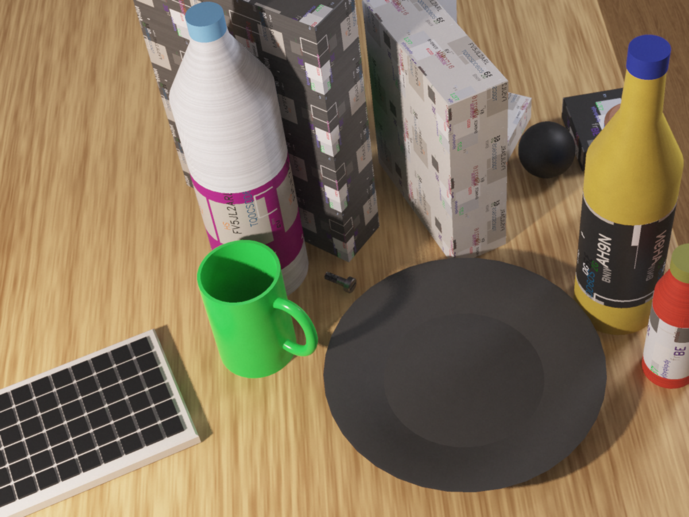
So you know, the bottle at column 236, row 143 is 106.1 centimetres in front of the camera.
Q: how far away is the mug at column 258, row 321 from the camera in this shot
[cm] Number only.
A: 111.2
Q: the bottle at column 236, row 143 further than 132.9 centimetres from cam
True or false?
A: false
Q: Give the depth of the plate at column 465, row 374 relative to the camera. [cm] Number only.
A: 115.4
